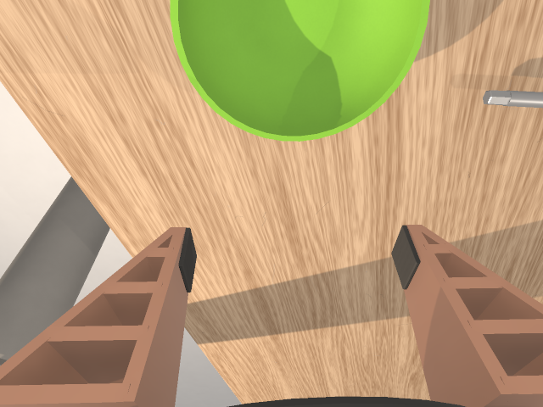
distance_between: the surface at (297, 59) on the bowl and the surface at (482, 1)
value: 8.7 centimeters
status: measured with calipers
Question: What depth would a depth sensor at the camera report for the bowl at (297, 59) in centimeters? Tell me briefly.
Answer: The distance from the camera to the bowl at (297, 59) is 17.4 centimeters.

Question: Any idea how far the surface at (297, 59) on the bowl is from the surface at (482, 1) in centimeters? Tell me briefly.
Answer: From the surface at (297, 59) on the bowl to the surface at (482, 1) it is 8.7 centimeters.

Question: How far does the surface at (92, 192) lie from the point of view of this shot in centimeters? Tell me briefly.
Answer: The z-distance from the camera to the surface at (92, 192) is 23.6 centimeters.

